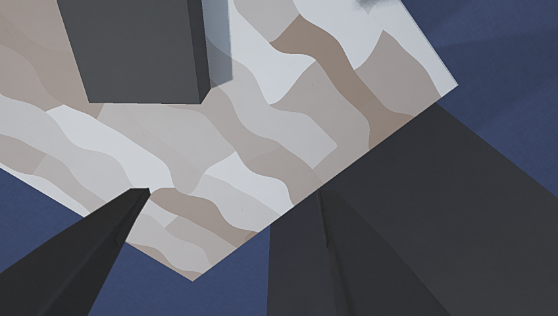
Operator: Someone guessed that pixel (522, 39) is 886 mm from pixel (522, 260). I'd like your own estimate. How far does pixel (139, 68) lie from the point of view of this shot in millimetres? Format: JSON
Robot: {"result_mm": 291}
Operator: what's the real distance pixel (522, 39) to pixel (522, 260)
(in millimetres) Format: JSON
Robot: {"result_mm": 1032}
